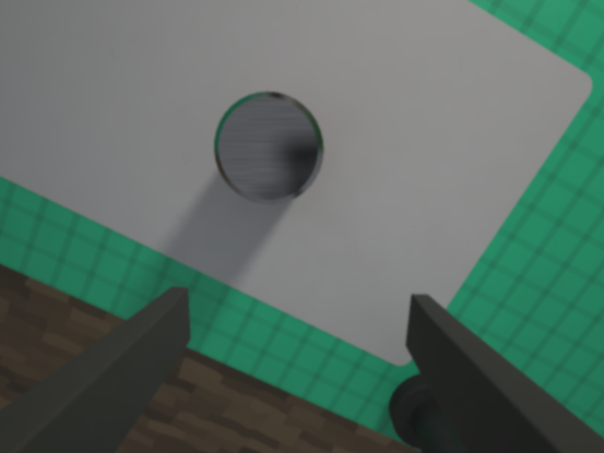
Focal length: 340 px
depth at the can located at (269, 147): 0.23 metres.
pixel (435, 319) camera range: 0.1 metres.
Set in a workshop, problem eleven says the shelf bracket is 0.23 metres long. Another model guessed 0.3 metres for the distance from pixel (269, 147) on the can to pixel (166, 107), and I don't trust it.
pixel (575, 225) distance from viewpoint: 0.35 metres.
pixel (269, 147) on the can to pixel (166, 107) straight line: 0.16 metres.
